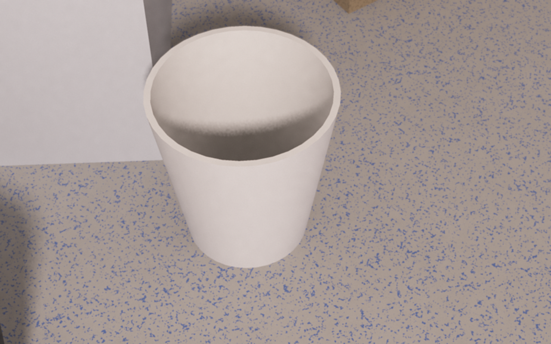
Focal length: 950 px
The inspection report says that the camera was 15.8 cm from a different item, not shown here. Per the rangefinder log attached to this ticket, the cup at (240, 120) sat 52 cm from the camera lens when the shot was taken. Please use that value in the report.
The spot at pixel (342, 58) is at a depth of 61.4 cm.
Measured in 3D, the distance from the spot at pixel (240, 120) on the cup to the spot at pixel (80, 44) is 9.5 cm.
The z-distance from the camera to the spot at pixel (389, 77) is 60.2 cm.
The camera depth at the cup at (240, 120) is 52 cm.
